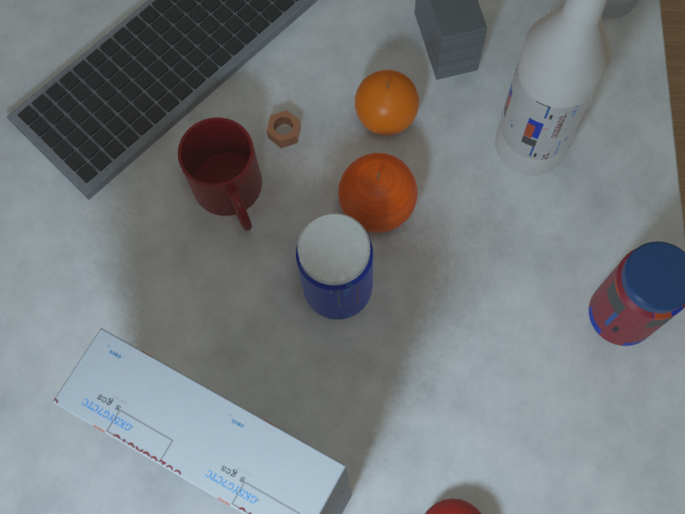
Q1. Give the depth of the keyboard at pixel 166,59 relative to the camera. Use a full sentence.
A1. The camera is separated from the keyboard at pixel 166,59 by 992 mm.

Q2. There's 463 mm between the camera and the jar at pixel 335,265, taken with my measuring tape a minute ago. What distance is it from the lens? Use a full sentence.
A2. The distance from the camera to the jar at pixel 335,265 is 463 mm.

